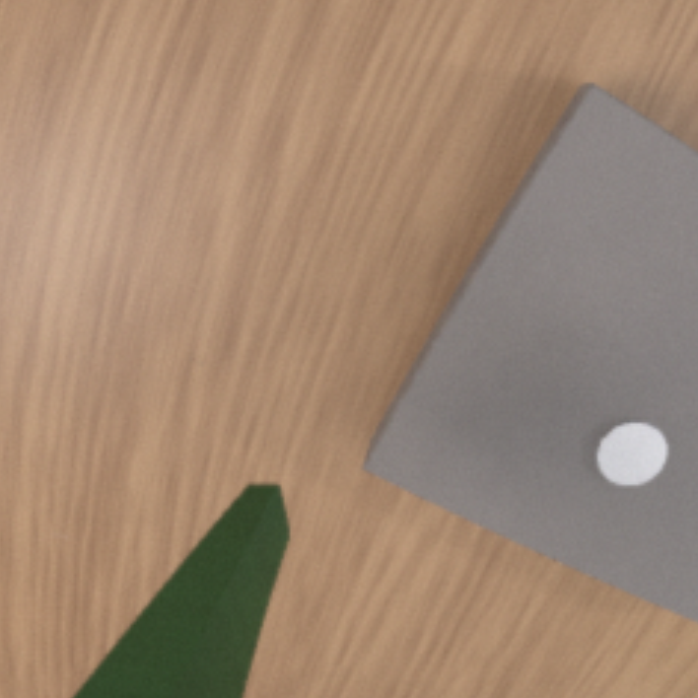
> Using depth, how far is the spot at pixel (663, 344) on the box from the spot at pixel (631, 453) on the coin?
3.3 centimeters
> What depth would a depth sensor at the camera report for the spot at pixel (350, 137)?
19.7 centimeters
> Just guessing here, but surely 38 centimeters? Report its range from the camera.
19.7 centimeters
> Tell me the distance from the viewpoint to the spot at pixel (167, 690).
10 centimeters
